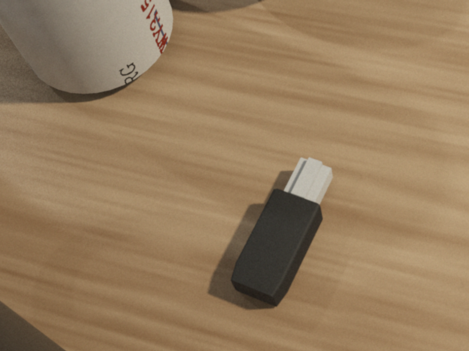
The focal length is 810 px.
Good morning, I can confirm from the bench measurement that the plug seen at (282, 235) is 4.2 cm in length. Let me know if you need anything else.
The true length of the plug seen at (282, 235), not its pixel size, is 4.2 cm.
